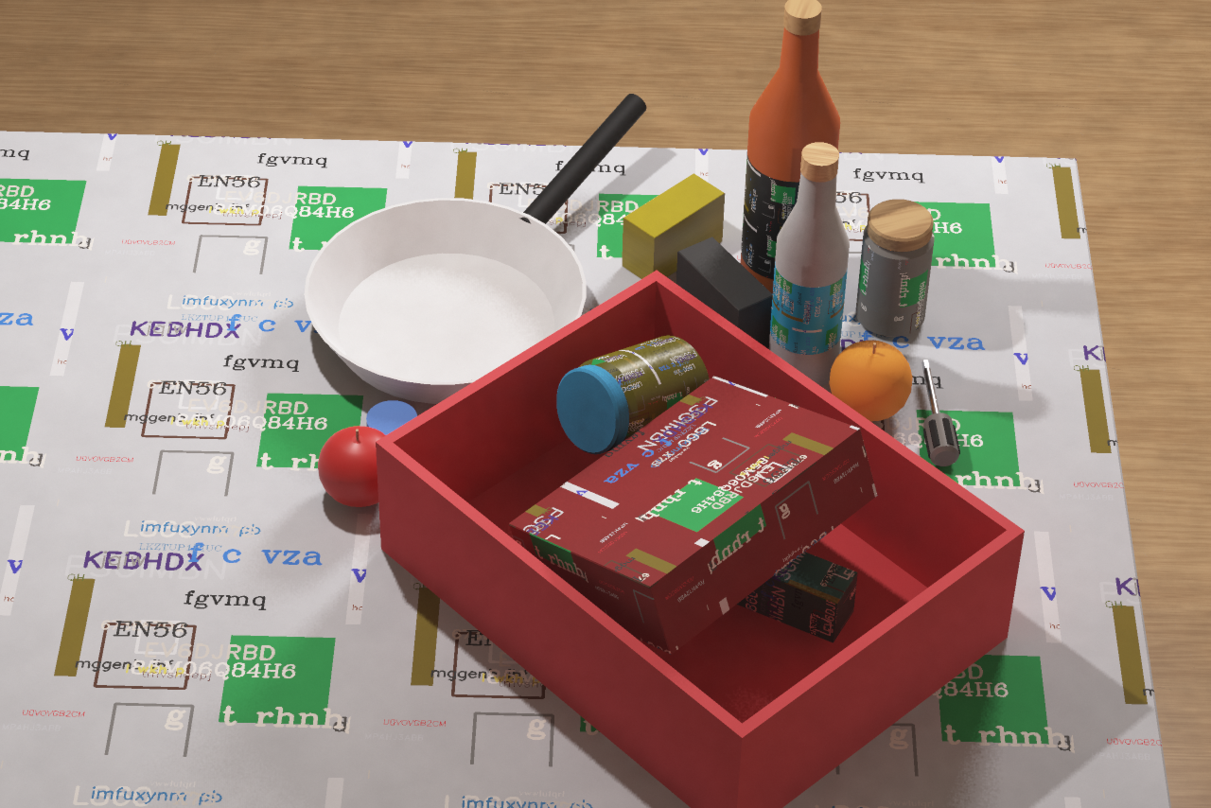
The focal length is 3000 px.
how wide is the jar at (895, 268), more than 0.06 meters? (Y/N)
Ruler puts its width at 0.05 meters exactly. N
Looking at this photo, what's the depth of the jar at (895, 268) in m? 2.11 meters
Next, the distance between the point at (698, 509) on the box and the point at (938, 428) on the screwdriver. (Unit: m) 0.28 meters
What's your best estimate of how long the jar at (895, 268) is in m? 0.1 meters
